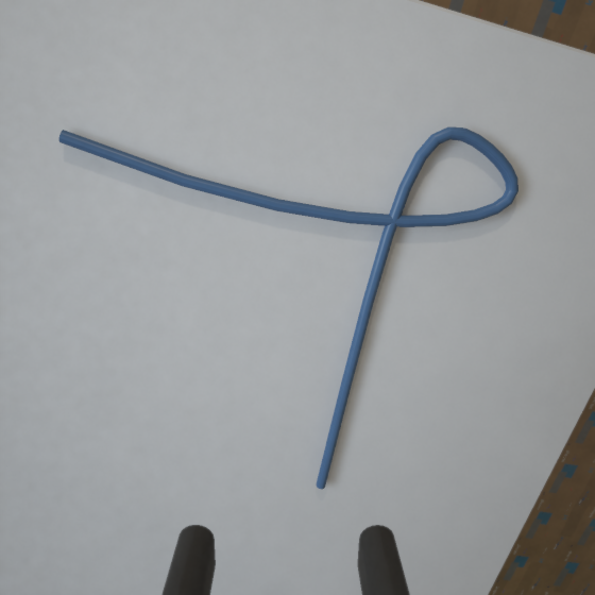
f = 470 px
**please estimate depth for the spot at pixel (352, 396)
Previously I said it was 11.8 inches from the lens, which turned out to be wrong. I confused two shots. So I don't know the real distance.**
Somewhere near 12.3 inches.

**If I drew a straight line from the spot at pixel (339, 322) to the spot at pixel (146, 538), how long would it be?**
roughly 8.5 inches

